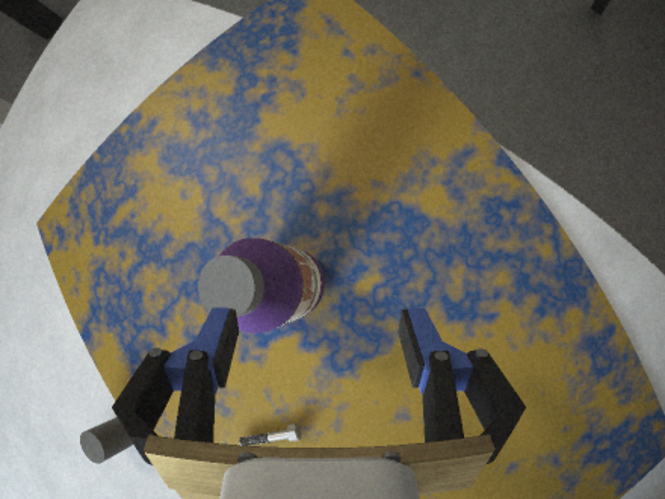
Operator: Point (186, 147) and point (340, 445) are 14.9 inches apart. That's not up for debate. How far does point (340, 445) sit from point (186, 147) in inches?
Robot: 14.9 inches
